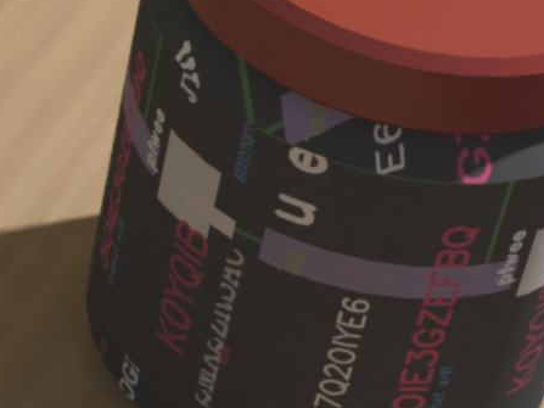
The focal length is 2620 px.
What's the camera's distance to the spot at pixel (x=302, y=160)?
39.7 cm.
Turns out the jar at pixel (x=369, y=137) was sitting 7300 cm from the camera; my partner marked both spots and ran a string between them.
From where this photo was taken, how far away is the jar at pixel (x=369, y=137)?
I think there's been a mix-up: it looks like 39.6 cm, not 7300 cm.
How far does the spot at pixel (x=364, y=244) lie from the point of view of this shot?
40.4 cm.
